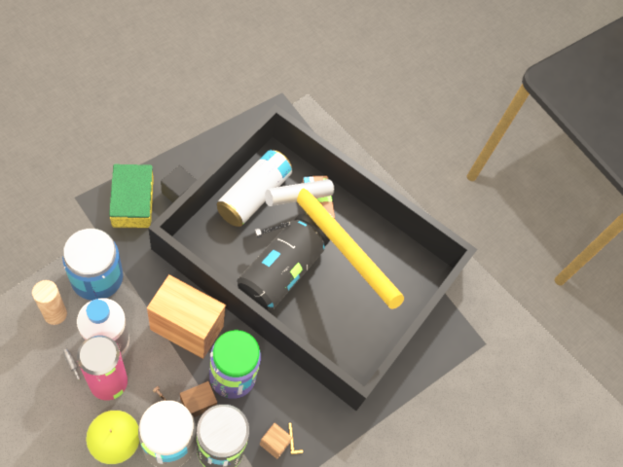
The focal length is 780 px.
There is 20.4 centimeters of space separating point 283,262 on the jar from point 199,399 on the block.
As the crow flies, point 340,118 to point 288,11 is 37.1 centimeters.
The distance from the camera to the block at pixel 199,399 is 95.4 centimeters.
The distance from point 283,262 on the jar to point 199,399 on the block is 20.4 centimeters.
